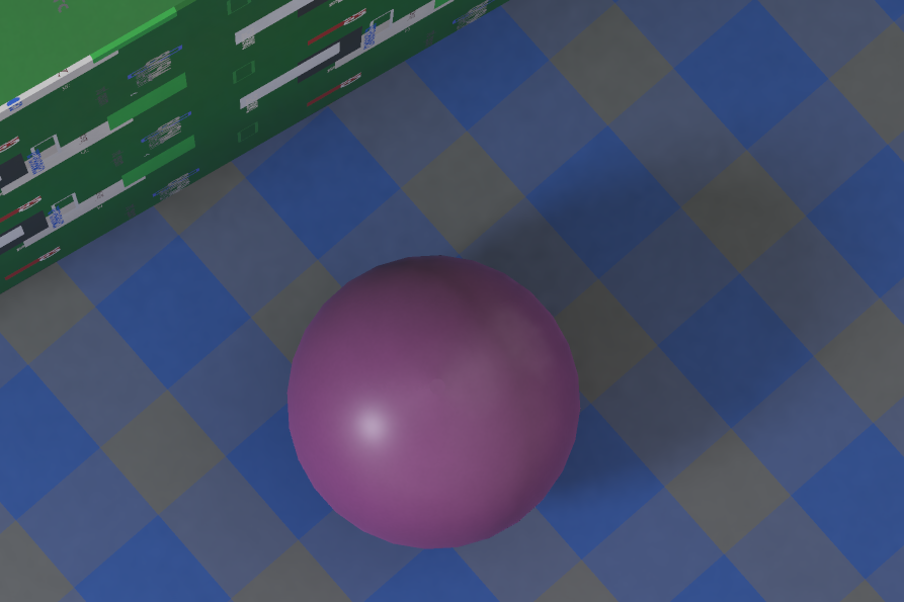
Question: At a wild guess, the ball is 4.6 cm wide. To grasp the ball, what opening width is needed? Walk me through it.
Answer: Depth ~ 90.8 cm
Endpoints: (289, 378), (576, 425)
Apparent size = sqrt((576 - 289)**2 + (425 - 378)**2) = 291 px
Focal length ~ 4740 px
Actual size = depth * apparent size / focal length = 90.8 * 291 / 4740 = 5.6 cm
